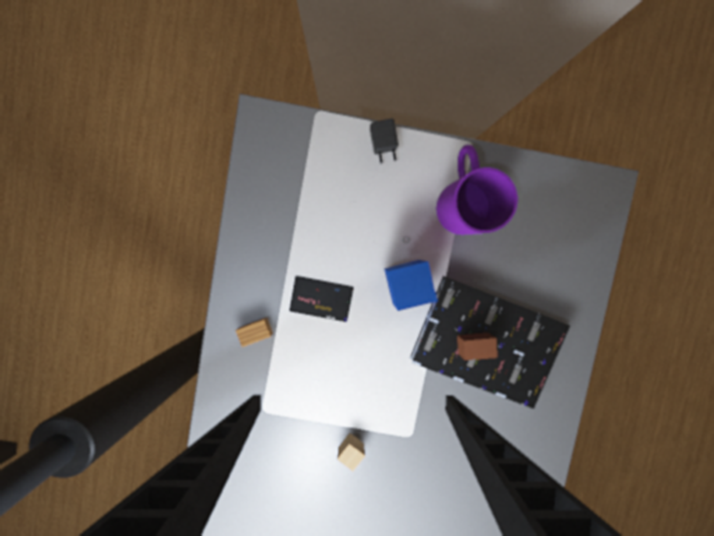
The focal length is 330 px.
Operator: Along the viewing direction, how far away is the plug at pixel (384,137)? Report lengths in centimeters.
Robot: Approximately 42.7 centimetres
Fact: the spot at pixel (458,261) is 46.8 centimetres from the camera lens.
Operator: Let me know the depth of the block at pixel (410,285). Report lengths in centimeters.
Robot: Approximately 41.5 centimetres
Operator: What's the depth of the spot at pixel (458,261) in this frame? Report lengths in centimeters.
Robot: 46.8 centimetres
